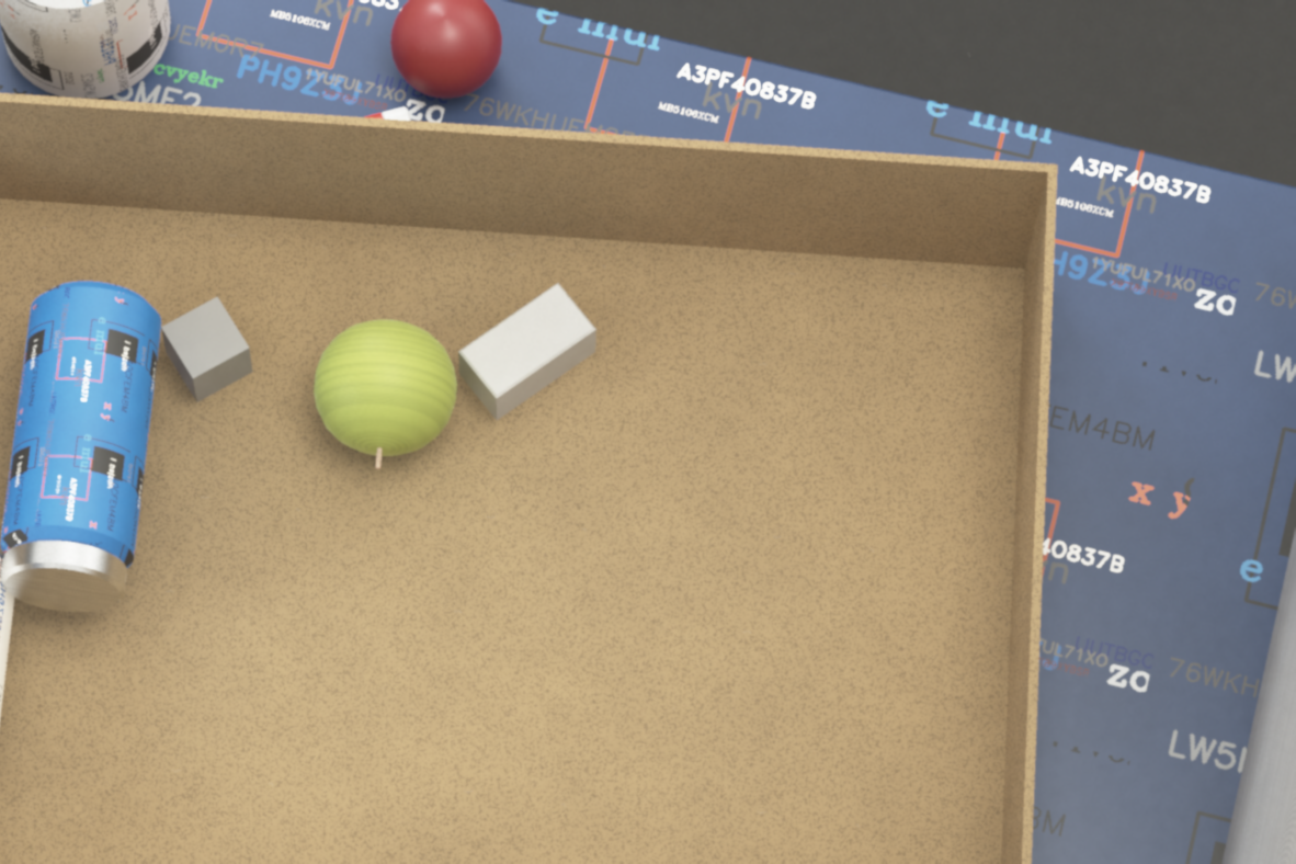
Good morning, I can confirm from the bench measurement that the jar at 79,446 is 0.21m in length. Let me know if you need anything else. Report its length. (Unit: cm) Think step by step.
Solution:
Actual span = 21.0 cm, as given
Answer: 21.0 cm
